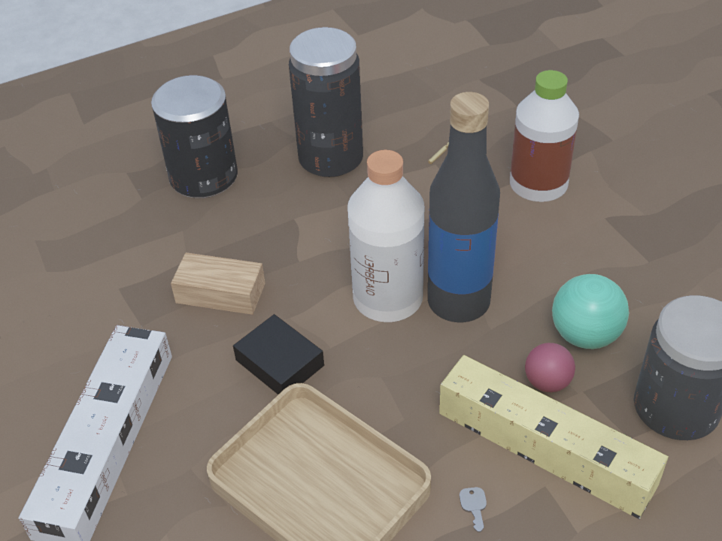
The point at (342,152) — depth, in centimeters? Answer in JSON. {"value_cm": 105.8}
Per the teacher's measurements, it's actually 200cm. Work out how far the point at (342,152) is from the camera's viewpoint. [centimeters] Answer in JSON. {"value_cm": 200}
